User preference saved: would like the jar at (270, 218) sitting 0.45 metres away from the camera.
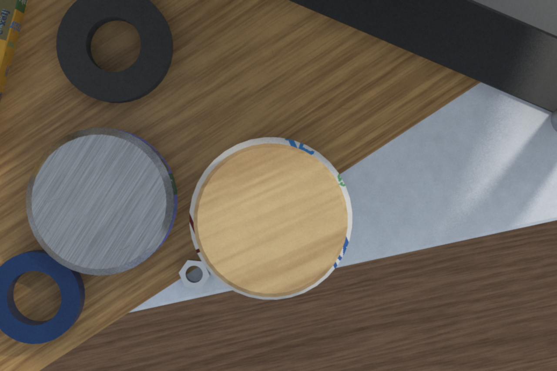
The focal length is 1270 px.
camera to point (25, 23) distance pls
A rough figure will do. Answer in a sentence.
It's roughly 0.75 metres from the lens.
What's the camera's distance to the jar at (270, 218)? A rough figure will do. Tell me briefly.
Around 0.62 metres.
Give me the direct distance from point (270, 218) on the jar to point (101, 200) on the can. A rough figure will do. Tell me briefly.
Close to 0.14 metres.
